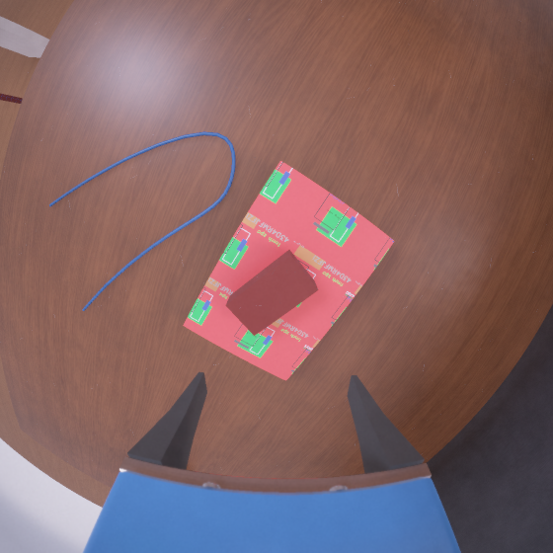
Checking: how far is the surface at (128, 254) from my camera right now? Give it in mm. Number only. 262
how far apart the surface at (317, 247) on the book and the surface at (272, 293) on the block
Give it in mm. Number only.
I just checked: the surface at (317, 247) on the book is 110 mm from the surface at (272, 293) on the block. 110
